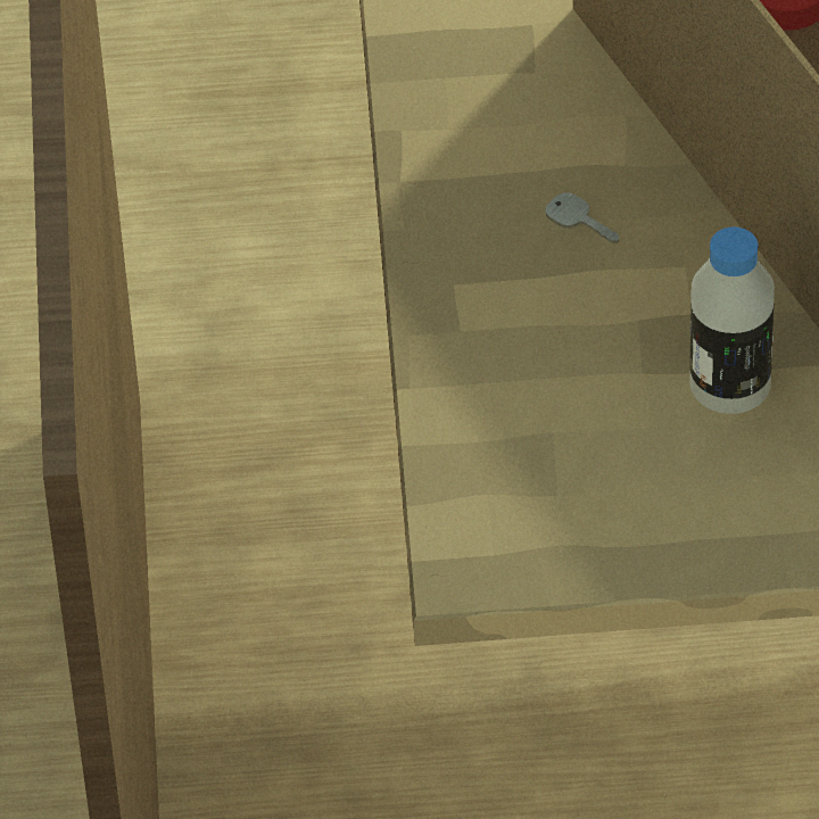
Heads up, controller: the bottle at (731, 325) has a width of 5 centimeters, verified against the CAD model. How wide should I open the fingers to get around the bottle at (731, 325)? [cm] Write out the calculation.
True size ~ 5.0 cm (as stated)
There's nothing to calculate: the width is 5.0 cm.
